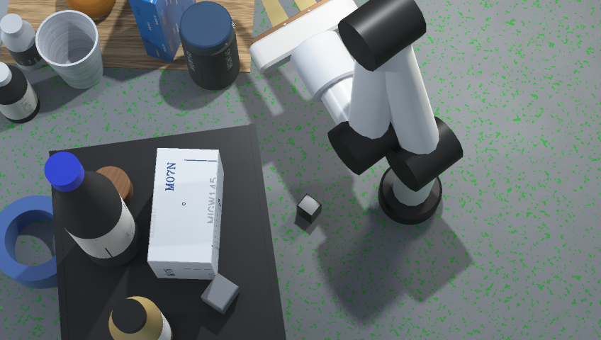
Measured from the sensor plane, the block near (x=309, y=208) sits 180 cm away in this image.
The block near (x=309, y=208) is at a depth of 180 cm.
